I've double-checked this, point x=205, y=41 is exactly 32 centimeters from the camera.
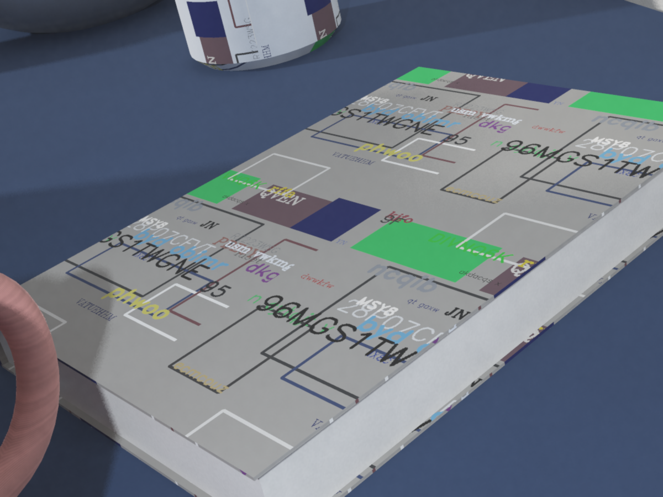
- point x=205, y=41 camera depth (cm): 32
